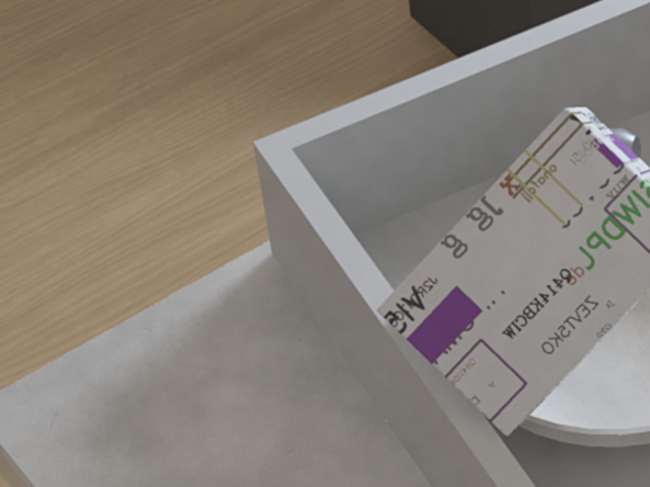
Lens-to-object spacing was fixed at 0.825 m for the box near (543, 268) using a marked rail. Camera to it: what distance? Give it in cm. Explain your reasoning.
Distance from the camera ≈ 82.5 cm (your figure)
No estimate is needed, so the answer is 82.5 cm.
